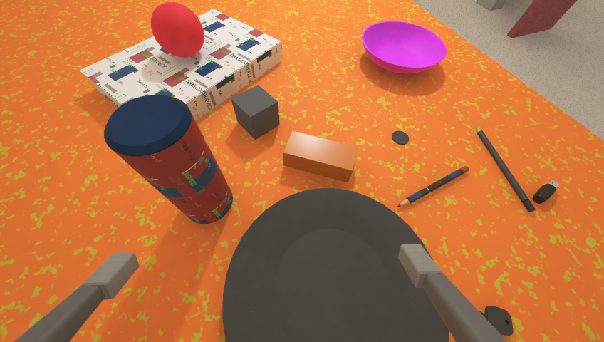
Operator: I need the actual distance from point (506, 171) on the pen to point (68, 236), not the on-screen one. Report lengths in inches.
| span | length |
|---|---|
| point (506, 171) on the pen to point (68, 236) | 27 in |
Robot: 27 in.
